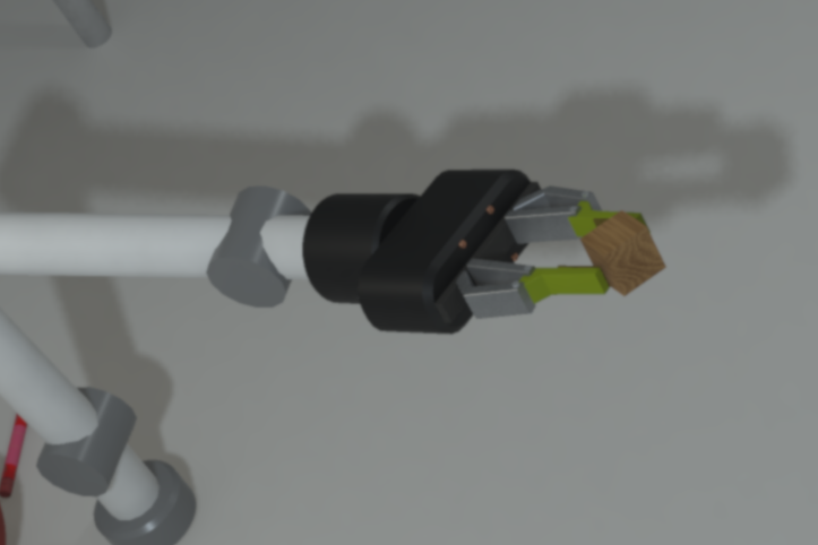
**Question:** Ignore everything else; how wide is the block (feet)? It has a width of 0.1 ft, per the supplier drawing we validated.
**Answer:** 0.1 ft

